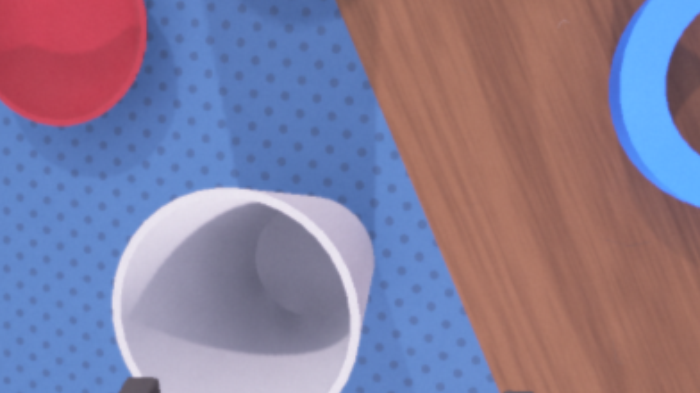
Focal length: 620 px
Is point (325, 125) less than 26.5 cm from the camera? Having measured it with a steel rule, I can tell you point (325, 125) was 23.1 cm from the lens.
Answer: yes
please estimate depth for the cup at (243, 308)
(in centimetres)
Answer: ~22.3 cm
